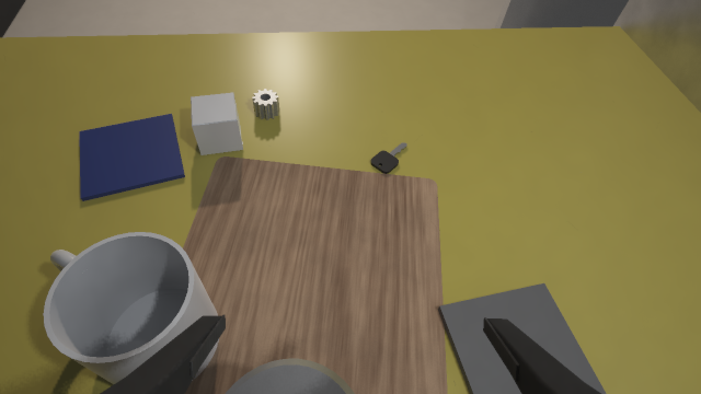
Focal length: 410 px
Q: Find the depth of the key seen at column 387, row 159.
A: Approx. 43.1 centimeters
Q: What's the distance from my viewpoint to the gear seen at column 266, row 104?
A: Approx. 44.4 centimeters
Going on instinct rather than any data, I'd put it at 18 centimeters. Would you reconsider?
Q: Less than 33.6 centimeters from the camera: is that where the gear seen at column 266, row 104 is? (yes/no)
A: No
